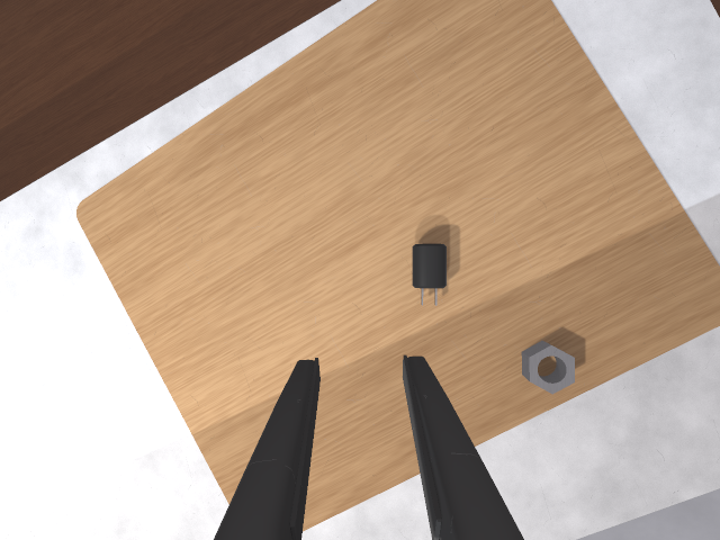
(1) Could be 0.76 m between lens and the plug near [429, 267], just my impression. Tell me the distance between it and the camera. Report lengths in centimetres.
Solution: 31.5
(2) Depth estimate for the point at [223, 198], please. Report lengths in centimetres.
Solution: 36.8
